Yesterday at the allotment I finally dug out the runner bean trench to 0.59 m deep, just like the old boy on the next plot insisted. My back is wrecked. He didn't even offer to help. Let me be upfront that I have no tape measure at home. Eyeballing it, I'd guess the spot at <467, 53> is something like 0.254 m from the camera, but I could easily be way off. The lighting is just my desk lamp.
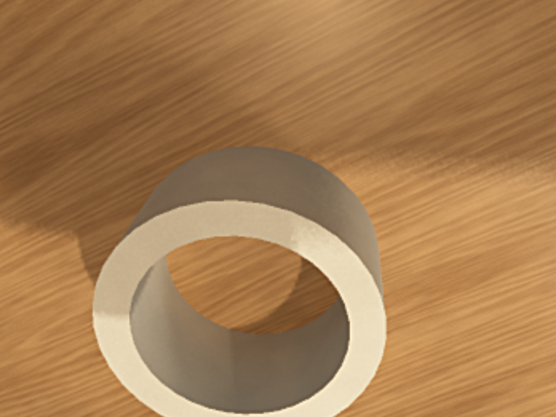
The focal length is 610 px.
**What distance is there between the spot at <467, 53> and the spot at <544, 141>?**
0.045 m

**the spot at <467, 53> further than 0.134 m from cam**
yep

